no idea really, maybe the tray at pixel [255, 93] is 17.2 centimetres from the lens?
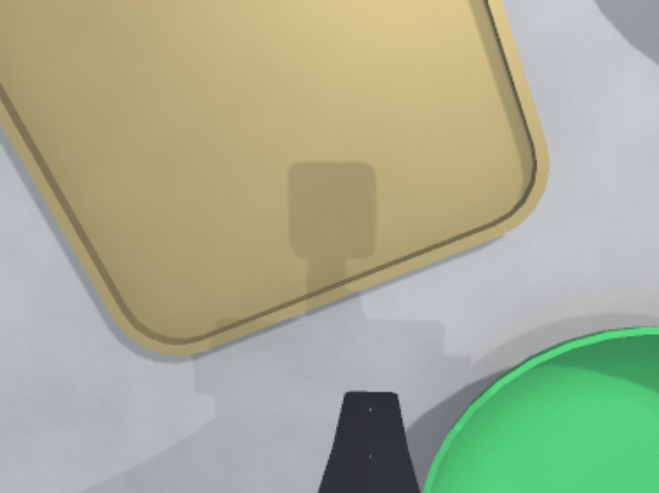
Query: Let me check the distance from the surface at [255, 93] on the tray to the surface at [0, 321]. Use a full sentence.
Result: A straight line from the surface at [255, 93] on the tray to the surface at [0, 321] would be 15.8 centimetres long.
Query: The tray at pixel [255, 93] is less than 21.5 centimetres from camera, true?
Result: no
